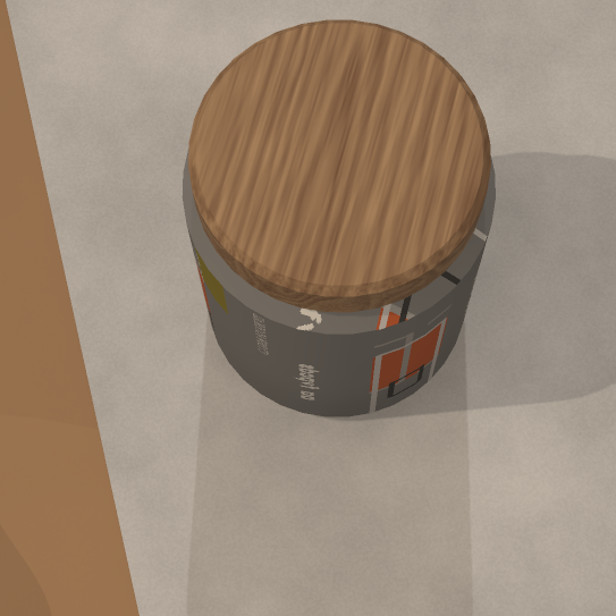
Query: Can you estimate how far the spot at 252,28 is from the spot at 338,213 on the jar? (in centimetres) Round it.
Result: About 15 centimetres.
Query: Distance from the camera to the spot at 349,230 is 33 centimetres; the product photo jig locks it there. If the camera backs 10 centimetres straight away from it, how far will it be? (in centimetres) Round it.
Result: 43 centimetres.
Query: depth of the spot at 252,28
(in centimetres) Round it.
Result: About 46 centimetres.
